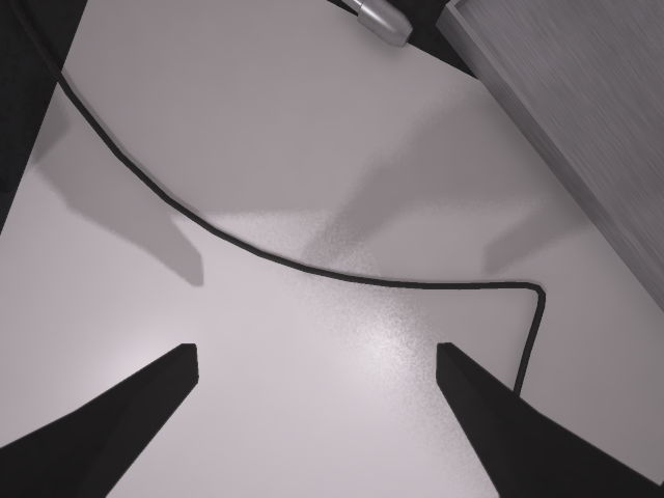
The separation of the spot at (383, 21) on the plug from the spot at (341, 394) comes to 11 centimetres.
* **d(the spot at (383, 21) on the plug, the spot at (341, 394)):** 11 centimetres
